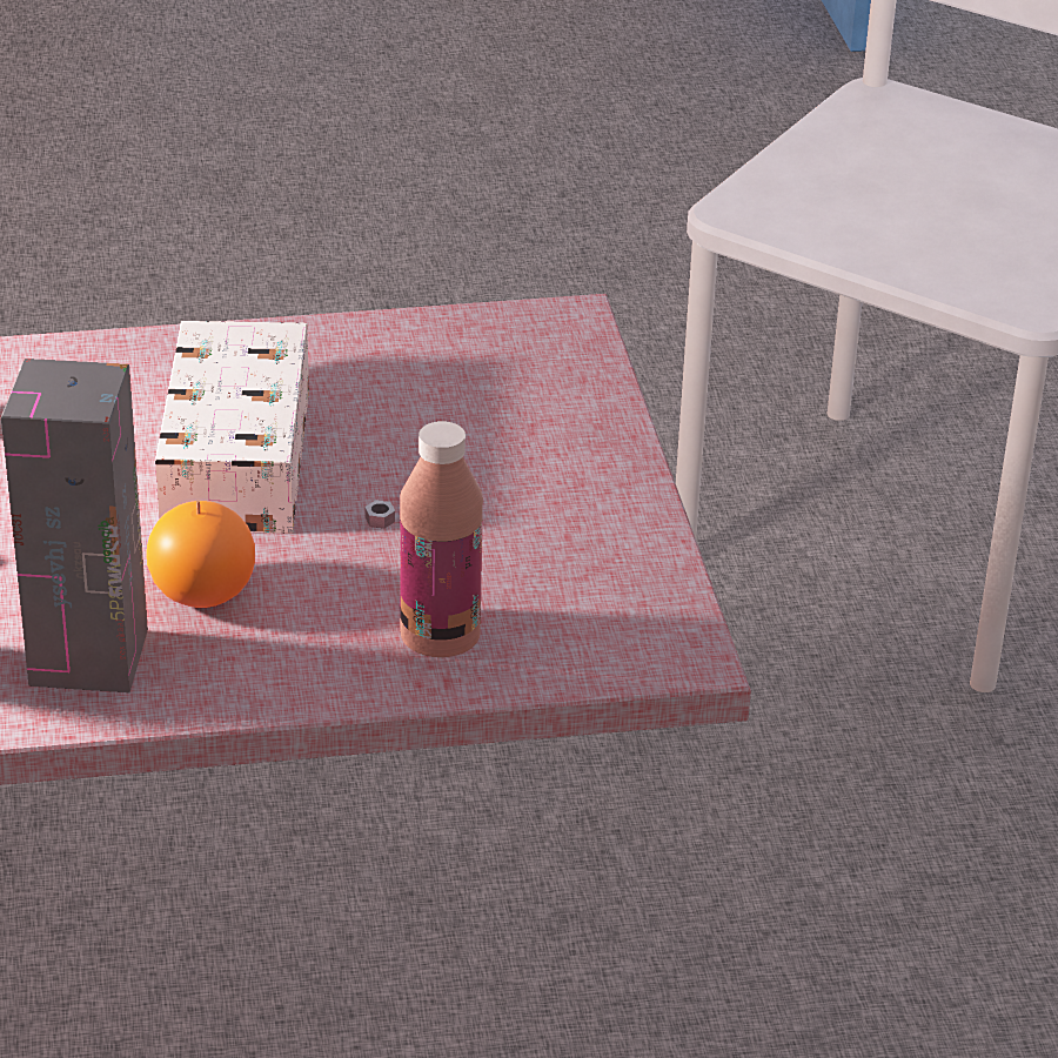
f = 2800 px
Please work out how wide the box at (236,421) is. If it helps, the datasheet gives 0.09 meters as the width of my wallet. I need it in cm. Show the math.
Distance ≈ 200.9 cm
Edge pixels: (164, 414), (304, 430)
Size in pixels = √((304 - 164)² + (430 - 414)²) = 141 px
True size = distance × size in pixels / focal length = 200.9 × 141 / 2800 = 10.1 cm
